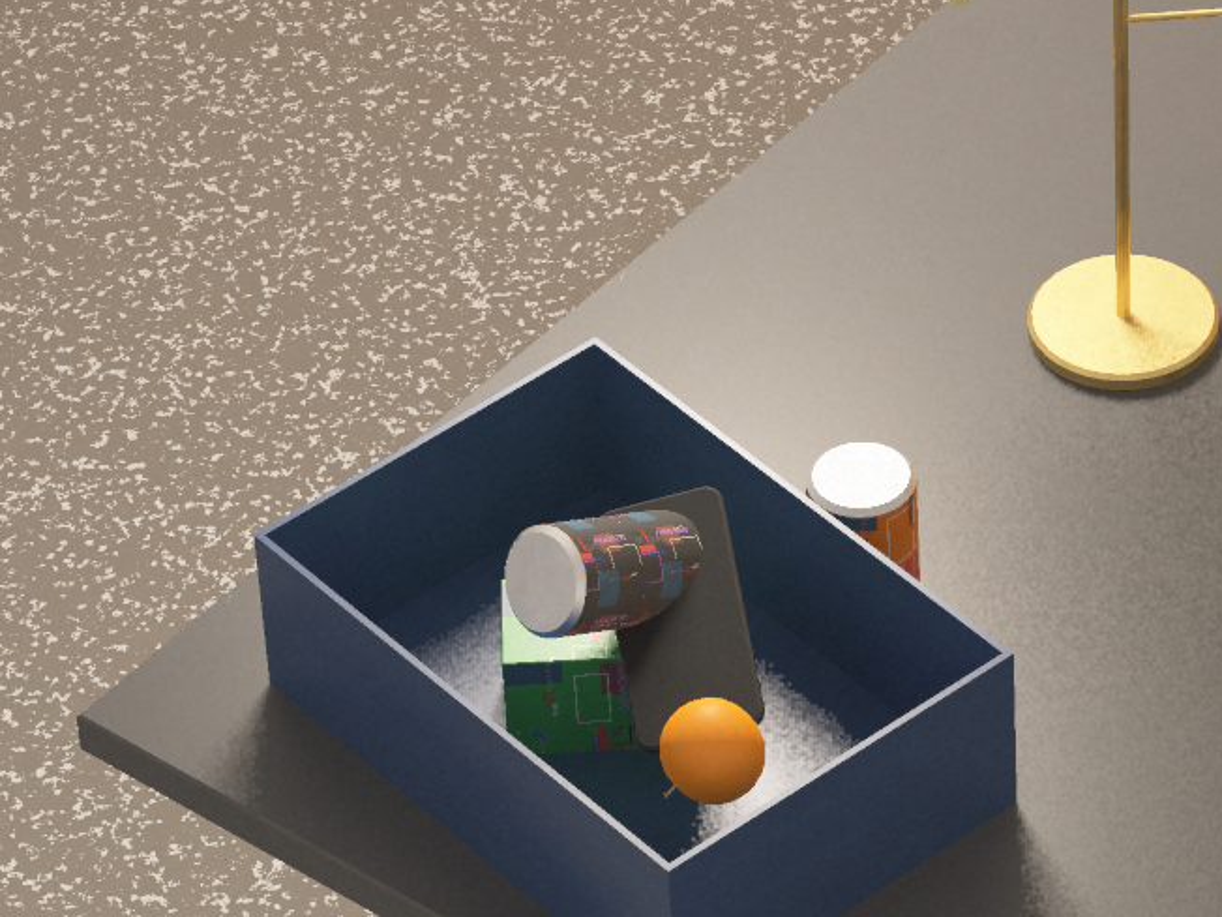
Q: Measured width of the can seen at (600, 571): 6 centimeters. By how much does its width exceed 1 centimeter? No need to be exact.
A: 5 centimeters.
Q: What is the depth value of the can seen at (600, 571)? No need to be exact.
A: 411 centimeters.
